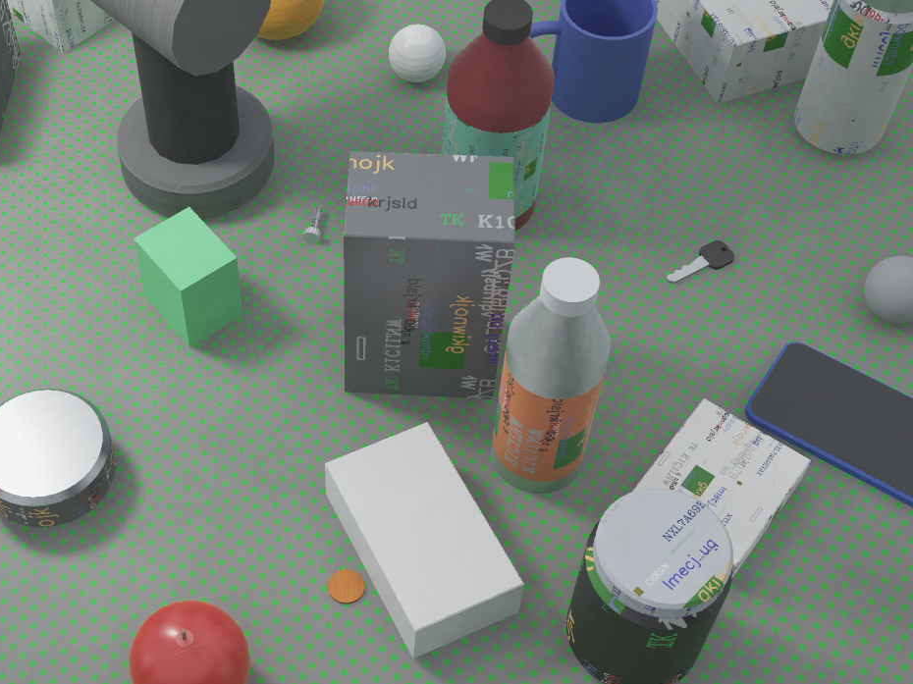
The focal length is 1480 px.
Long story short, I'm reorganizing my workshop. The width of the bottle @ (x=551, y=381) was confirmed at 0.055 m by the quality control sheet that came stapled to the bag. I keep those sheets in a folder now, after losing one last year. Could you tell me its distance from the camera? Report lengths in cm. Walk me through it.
Actual size = 5.5 cm, as given
Opposite edges: (503, 365), (601, 385)
Size in the image = √((601 - 503)² + (385 - 365)²) = 100 px
Distance from the camera = focal length · actual size / size in the image = 1480 · 5.5 / 100 = 81.4 cm
